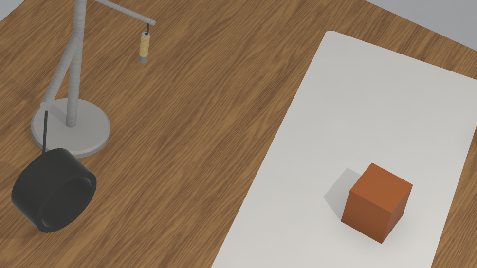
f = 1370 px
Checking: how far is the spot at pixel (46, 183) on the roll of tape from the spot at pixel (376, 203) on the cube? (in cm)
42
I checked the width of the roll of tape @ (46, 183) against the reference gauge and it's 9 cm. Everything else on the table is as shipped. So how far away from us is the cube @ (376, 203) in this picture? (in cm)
174
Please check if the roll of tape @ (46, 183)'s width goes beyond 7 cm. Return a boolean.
True
